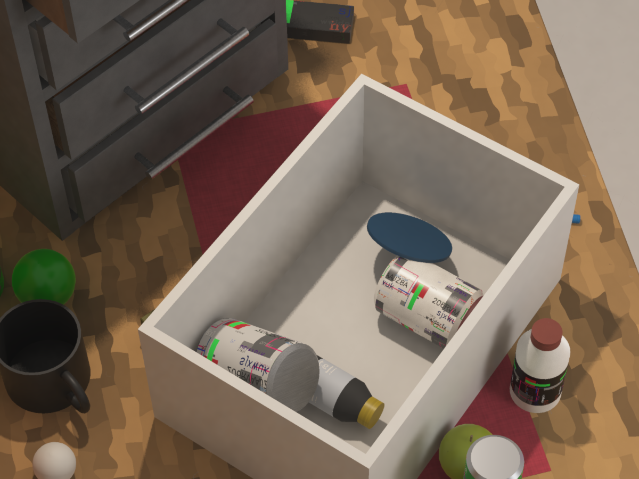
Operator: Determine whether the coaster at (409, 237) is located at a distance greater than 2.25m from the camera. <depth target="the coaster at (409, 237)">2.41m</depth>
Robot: yes
